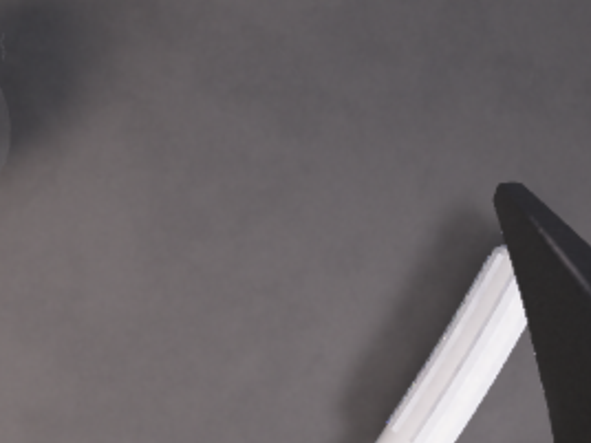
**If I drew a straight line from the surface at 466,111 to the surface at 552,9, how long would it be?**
4.9 centimeters

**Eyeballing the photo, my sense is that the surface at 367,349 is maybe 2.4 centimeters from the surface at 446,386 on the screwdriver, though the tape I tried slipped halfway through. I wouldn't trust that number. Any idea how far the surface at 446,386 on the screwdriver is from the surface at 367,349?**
2.6 centimeters

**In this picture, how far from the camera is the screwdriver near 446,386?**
16.4 centimeters

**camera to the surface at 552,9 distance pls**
18.9 centimeters

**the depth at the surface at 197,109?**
16.6 centimeters

